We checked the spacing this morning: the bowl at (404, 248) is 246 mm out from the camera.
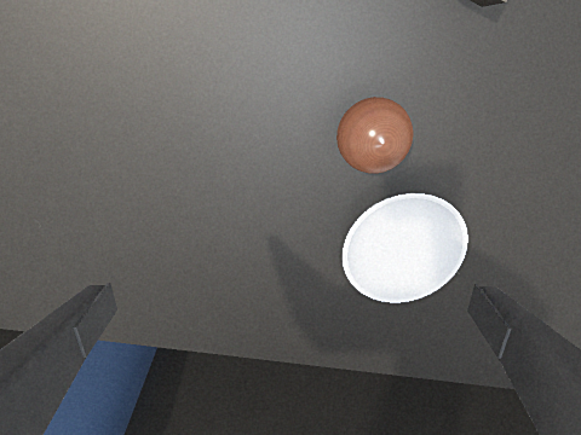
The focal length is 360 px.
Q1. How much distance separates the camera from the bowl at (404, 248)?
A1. 246 mm

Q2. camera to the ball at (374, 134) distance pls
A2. ~176 mm

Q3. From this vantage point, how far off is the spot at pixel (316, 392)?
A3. ~560 mm

